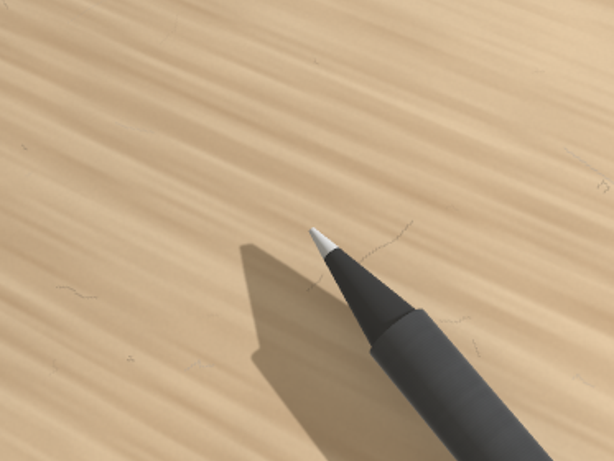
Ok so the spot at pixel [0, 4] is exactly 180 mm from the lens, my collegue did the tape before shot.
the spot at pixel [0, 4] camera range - 180 mm
